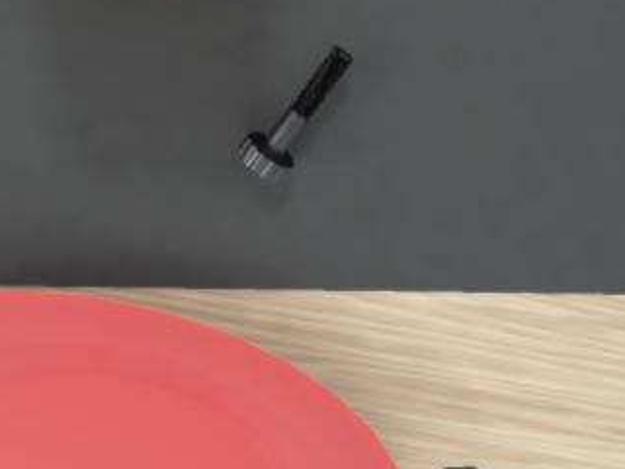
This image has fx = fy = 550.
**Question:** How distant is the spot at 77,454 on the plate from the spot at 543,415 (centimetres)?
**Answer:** The Euclidean distance from the spot at 77,454 on the plate to the spot at 543,415 measures 18.5 centimetres.

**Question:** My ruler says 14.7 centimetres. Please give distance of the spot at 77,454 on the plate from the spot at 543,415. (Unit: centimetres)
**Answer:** The distance from the spot at 77,454 on the plate to the spot at 543,415 is 14.7 centimetres.

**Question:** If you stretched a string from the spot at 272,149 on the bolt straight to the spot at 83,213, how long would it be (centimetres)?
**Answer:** From the spot at 272,149 on the bolt to the spot at 83,213 it is 5.1 centimetres.

